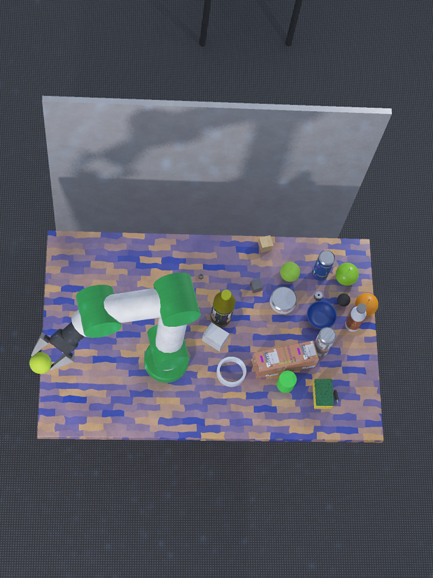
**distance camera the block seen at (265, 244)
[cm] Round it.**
Approximately 367 cm.

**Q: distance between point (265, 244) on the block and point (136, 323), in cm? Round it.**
Straight line: 50 cm.

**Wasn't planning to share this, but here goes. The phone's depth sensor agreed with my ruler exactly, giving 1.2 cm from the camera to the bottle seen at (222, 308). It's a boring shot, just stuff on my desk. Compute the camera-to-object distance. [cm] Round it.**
That 1.2 cm doesn't fit this picture. I'd estimate 345 cm.

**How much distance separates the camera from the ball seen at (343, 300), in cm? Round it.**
Around 361 cm.

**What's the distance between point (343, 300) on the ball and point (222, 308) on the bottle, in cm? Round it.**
That's roughly 42 cm.

